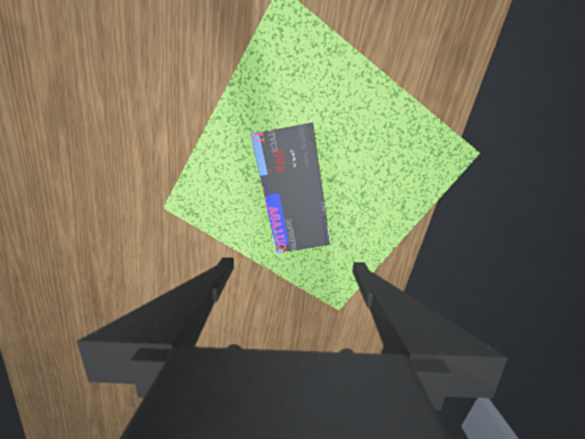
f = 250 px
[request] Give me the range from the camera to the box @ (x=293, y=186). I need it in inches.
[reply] About 13 inches.
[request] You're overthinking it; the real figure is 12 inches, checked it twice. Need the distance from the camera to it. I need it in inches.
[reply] 12 inches.
